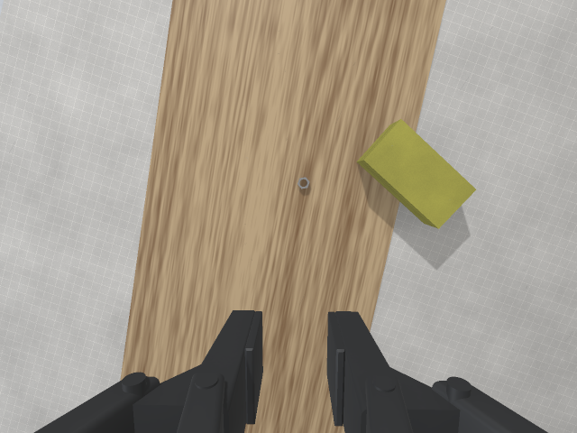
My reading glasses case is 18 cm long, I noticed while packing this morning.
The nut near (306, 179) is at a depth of 29.4 cm.
